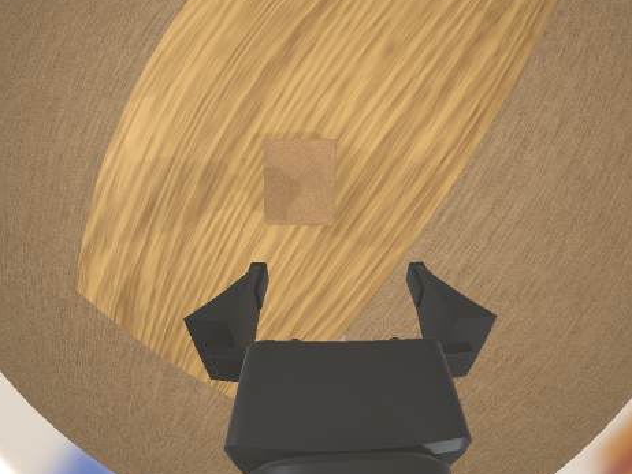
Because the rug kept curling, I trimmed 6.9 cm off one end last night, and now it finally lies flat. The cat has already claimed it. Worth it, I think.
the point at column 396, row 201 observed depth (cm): 39
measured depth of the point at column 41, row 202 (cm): 133
